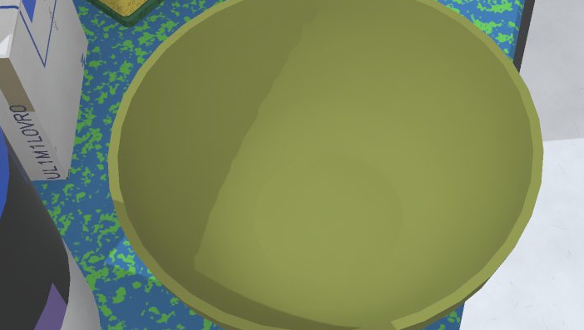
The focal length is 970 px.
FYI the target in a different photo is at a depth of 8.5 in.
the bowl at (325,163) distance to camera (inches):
13.6
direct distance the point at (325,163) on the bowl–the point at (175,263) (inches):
2.9
